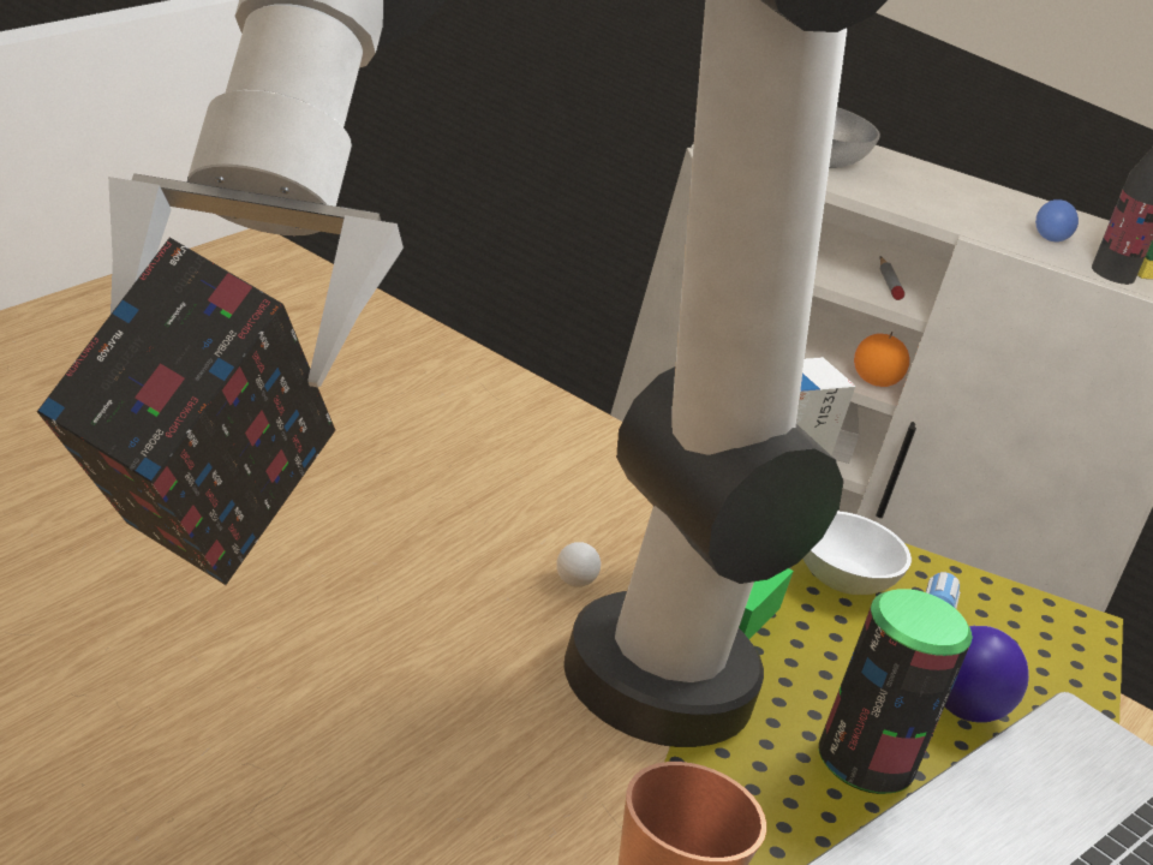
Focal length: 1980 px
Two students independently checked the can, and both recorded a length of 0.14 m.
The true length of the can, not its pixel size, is 0.14 m.
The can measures 0.07 m across.
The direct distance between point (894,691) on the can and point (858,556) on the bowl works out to 0.3 m.
